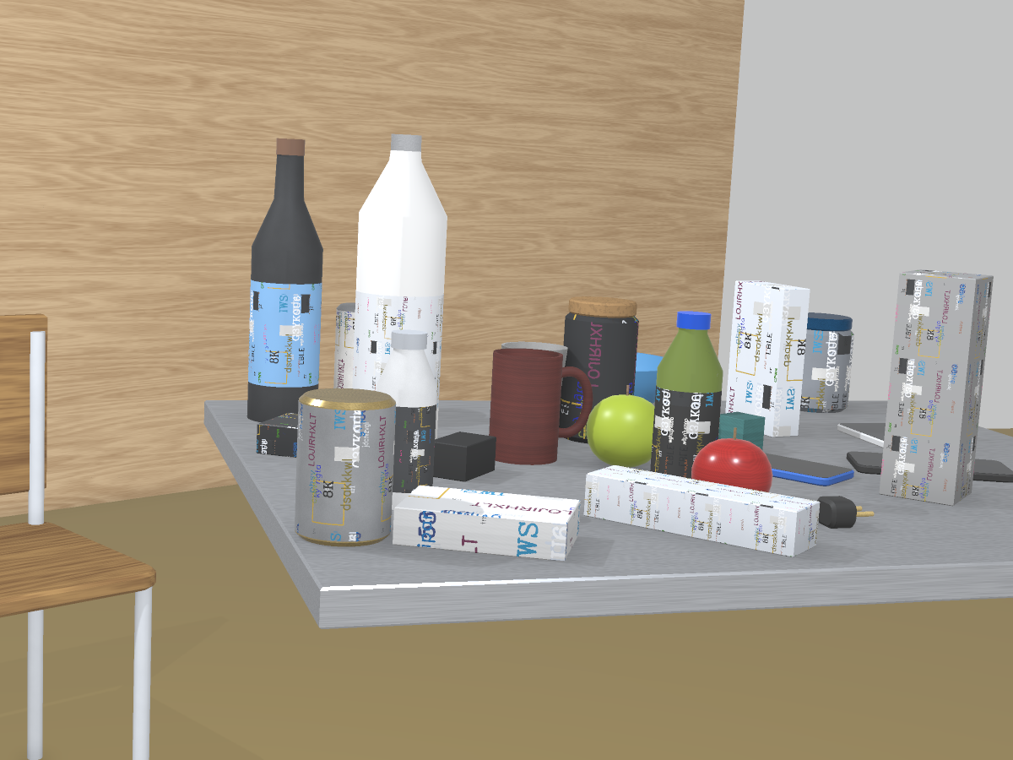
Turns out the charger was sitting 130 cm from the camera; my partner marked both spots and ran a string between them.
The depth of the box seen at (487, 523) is 116.3 cm.
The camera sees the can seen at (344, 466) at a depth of 115.2 cm.
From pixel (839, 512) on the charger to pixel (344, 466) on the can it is 44.2 cm.
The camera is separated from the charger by 130 cm.
